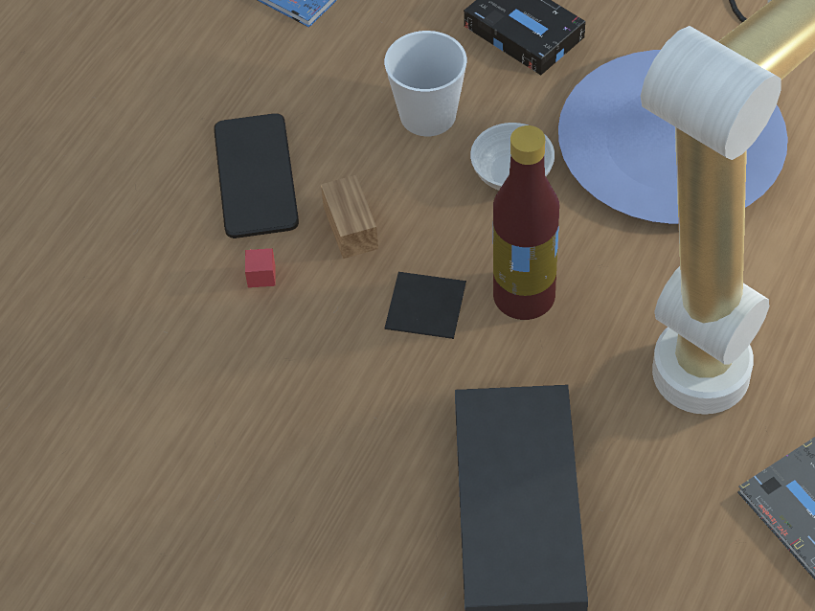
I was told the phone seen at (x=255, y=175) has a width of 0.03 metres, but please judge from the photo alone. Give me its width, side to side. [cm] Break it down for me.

Distance ≈ 180.6 cm
Endpoints: (220, 180), (291, 170)
Span in the image = √((291 − 220)² + (180 − 170)²) = 72 px
Focal length ≈ 1790 px
Actual span = distance × span in the image ÷ focal length = 180.6 × 72 ÷ 1790 = 7.3 cm
